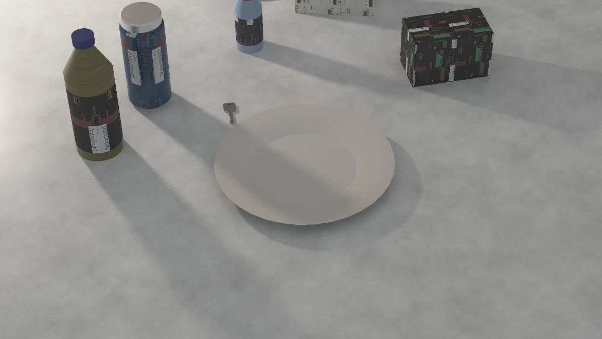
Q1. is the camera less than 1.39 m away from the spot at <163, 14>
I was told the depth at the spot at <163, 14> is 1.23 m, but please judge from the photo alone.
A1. No

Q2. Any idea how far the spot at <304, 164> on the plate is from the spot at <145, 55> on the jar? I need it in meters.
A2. 0.27 m

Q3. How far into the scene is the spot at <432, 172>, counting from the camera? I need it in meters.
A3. 1.72 m

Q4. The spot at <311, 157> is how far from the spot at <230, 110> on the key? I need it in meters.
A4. 0.16 m

